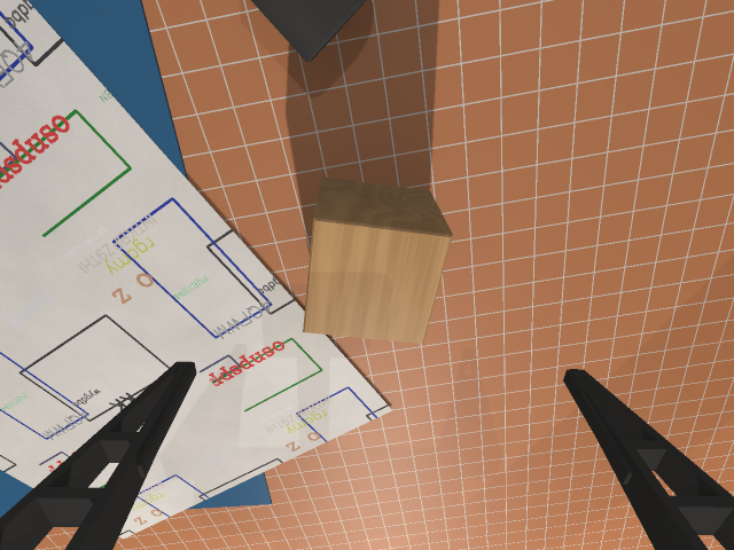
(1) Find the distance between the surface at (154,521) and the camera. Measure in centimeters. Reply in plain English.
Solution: Depth: 27cm.
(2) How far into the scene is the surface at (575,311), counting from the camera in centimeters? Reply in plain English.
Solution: The depth is 20cm.
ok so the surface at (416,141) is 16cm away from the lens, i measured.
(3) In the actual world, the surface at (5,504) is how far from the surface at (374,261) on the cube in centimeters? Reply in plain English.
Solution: It comes to 29cm.
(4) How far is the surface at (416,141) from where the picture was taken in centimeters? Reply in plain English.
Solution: Depth: 16cm.
